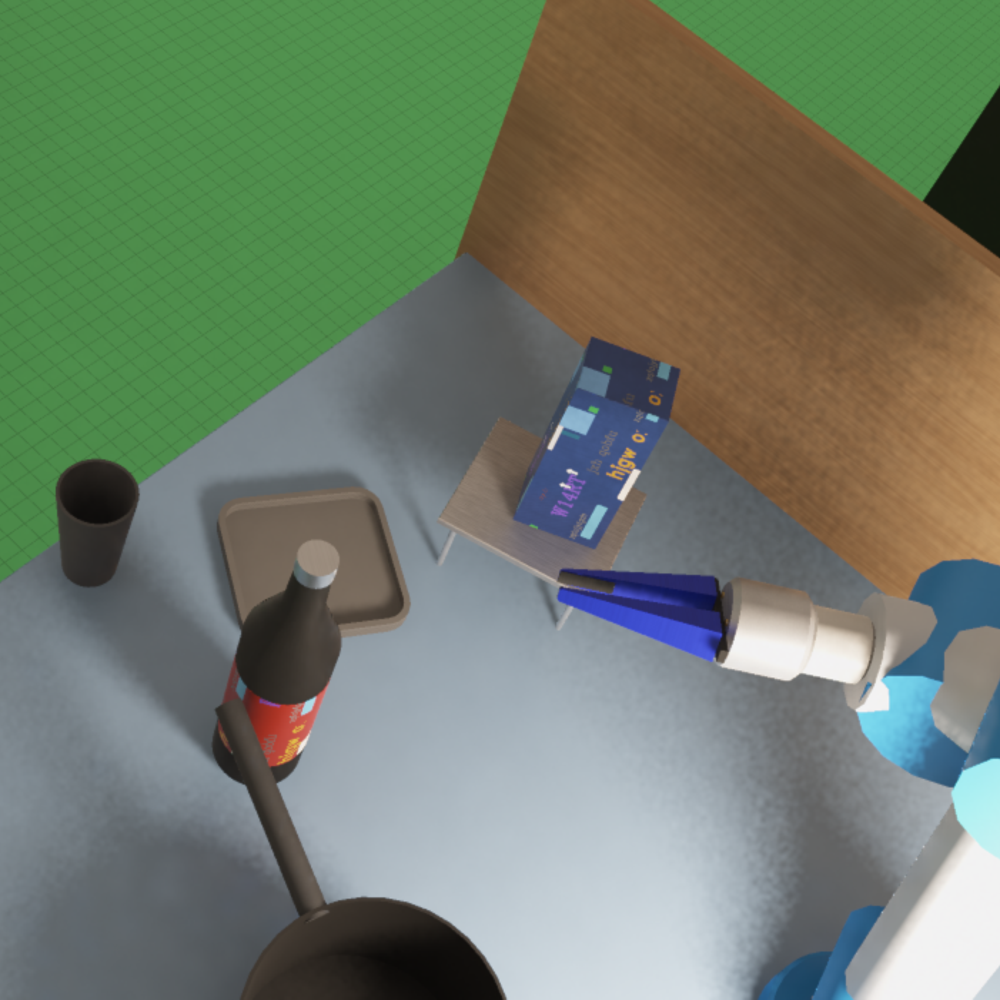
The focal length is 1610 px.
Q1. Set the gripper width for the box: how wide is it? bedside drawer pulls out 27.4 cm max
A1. approximately 8.7 cm

